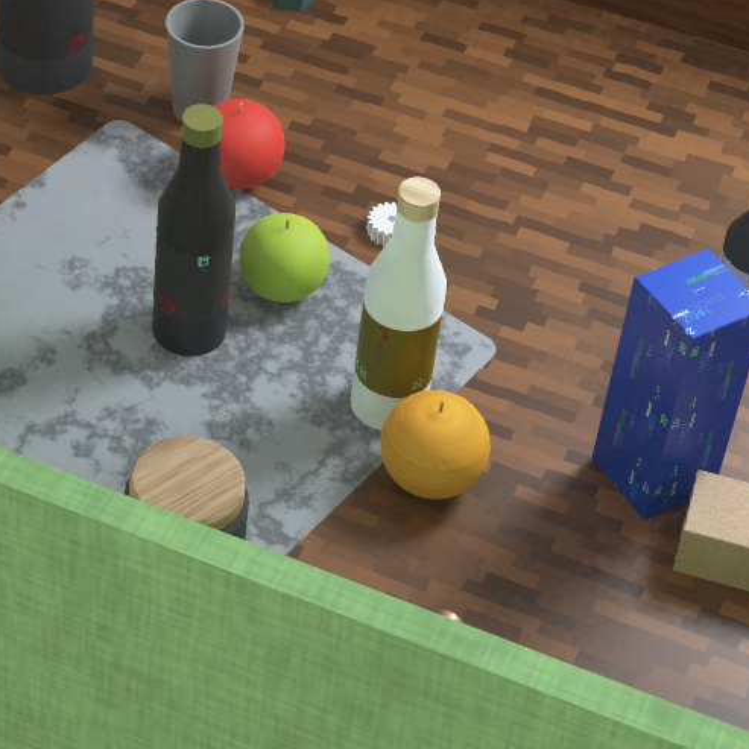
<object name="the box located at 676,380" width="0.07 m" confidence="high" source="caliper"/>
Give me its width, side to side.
0.07 m
